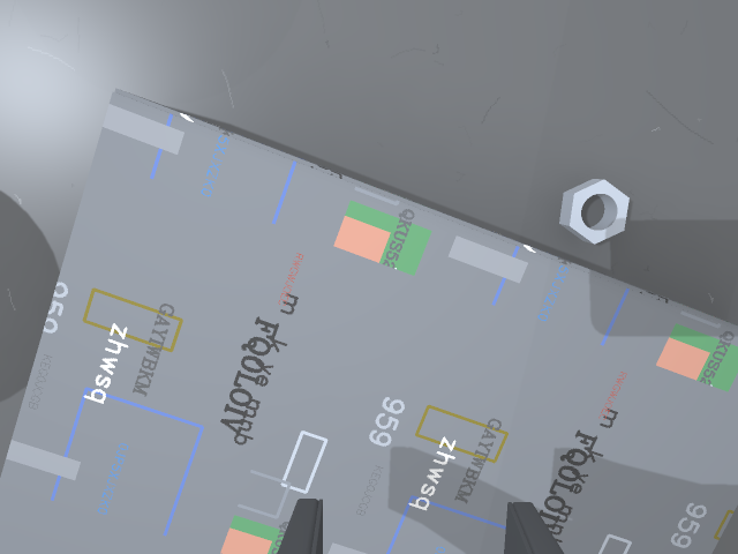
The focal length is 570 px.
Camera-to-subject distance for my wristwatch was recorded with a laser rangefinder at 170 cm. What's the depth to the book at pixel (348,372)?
14.2 cm.
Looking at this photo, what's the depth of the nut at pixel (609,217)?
16.8 cm.
